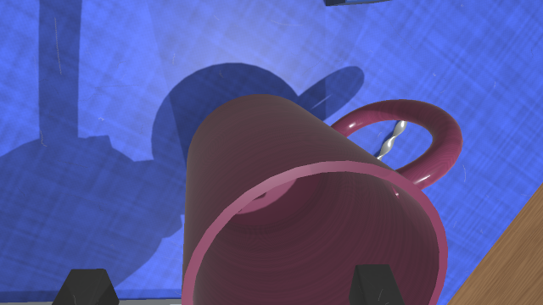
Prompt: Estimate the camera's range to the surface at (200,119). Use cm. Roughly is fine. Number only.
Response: 20

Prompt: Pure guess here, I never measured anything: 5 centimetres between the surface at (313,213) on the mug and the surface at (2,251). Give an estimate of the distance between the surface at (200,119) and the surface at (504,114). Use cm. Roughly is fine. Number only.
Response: 19

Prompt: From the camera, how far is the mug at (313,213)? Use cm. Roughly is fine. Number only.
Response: 21

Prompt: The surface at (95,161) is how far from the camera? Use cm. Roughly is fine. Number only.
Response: 19

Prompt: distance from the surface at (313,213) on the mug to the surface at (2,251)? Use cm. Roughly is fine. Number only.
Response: 17

